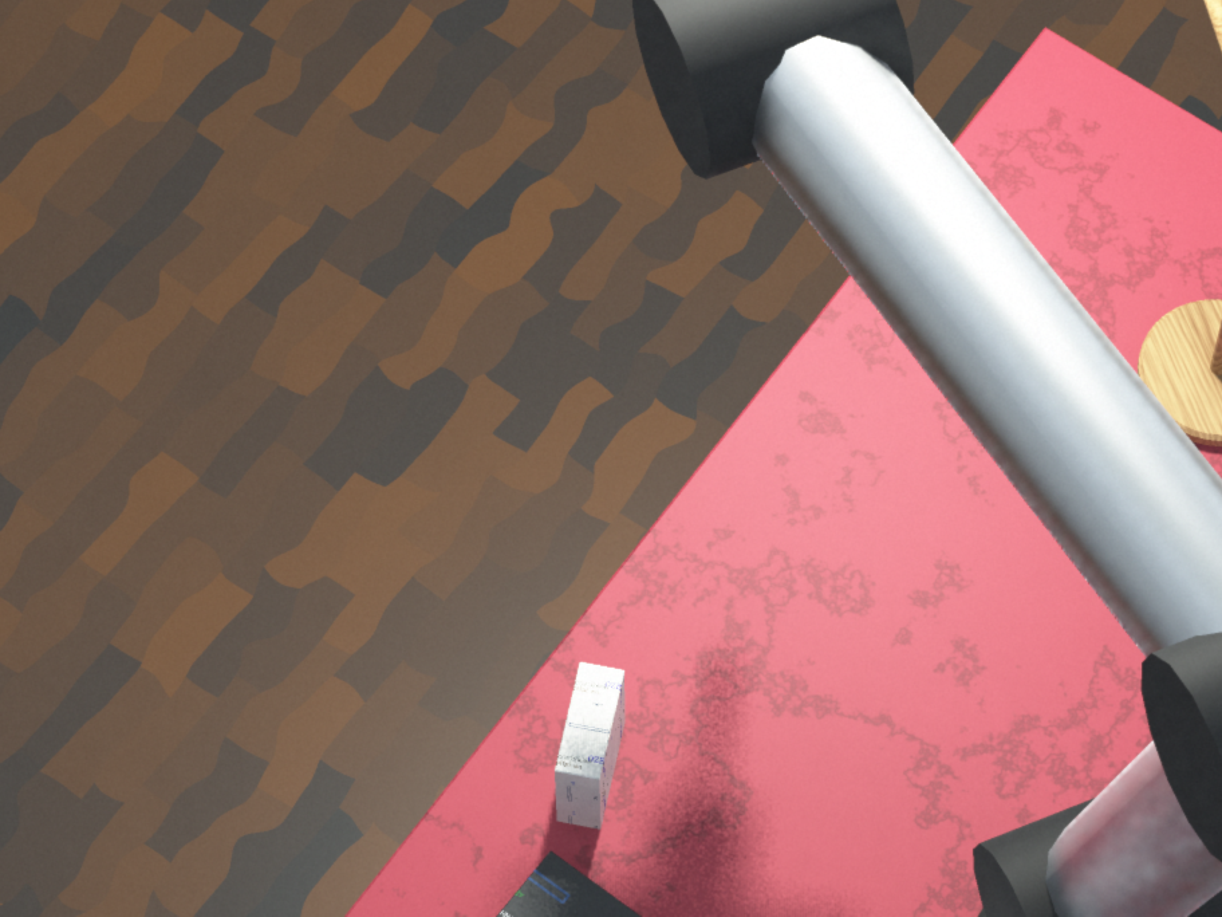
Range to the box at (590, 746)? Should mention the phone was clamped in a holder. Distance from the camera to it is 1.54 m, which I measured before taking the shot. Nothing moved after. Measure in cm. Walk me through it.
Distance = 154.0 cm (from the question)
No estimate is needed, so the answer is 154.0 cm.
